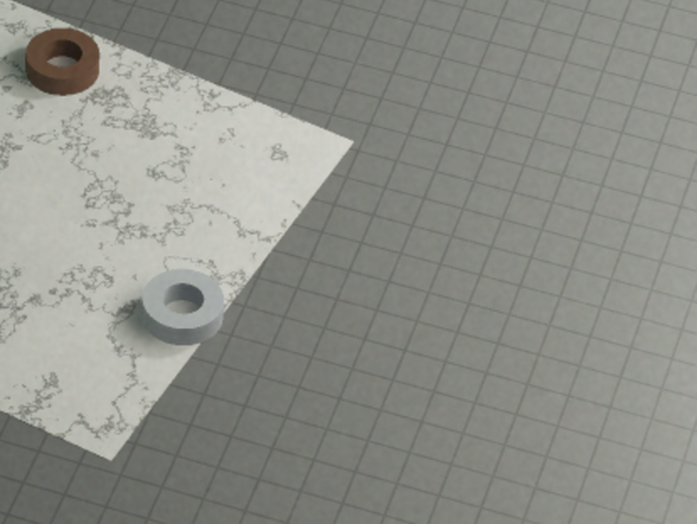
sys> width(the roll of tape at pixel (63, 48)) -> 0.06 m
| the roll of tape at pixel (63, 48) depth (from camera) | 3.19 m. |
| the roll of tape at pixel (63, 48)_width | 0.06 m. |
